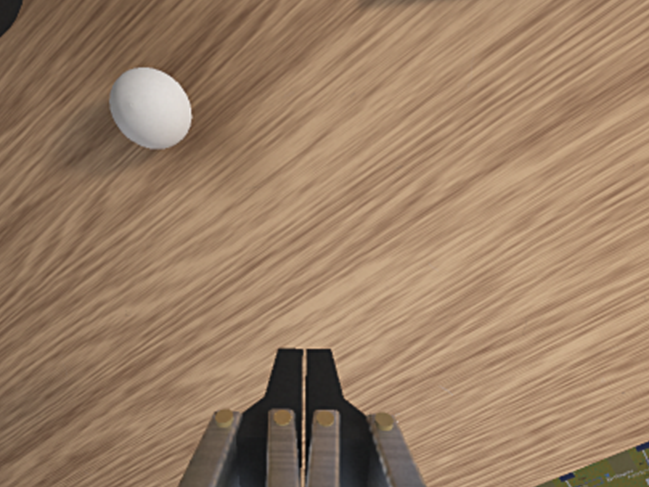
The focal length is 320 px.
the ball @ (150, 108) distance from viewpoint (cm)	15
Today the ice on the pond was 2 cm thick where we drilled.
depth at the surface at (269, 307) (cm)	22
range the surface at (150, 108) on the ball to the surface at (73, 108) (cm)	8
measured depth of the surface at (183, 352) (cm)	23
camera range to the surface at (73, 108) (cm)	18
